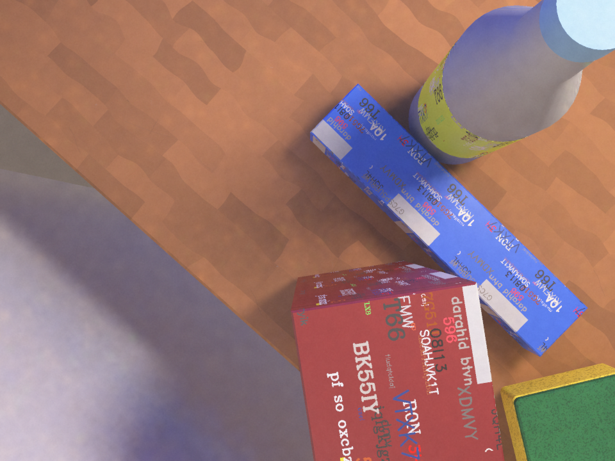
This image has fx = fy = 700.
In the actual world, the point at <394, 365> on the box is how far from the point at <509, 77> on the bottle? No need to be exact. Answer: 13 cm
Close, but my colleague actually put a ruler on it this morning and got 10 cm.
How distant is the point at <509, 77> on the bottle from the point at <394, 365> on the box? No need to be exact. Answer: 10 cm
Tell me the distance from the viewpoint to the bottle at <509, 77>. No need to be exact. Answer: 23 cm
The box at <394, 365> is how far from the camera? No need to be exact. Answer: 21 cm
